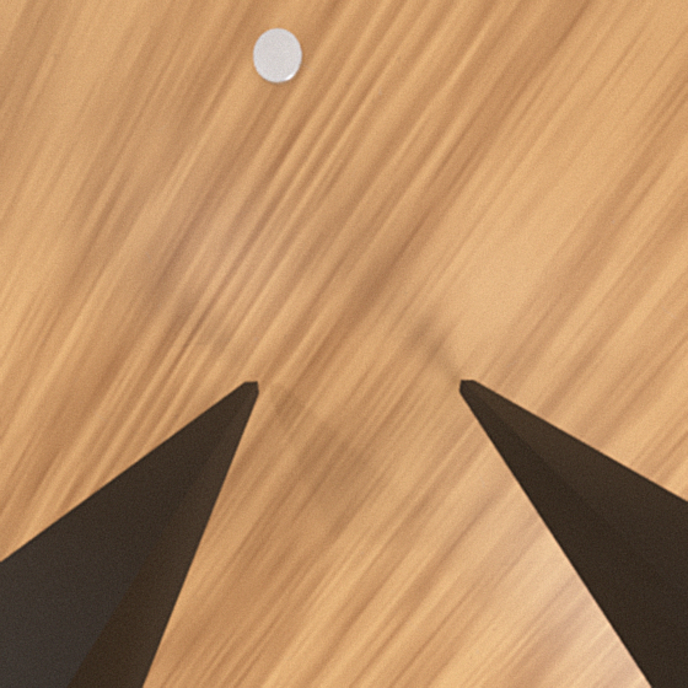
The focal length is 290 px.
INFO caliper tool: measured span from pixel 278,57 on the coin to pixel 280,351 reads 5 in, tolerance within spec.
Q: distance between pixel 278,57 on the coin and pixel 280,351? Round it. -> 5 in
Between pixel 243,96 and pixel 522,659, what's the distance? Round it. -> around 12 in
